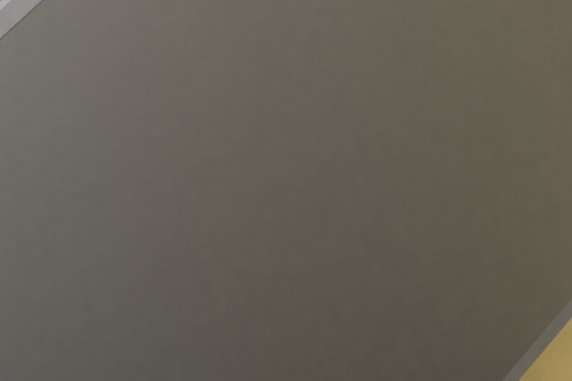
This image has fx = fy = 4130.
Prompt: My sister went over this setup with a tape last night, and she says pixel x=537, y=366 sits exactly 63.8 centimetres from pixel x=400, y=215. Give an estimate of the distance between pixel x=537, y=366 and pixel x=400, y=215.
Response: 63.8 centimetres

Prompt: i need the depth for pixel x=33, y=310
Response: 137.5 centimetres

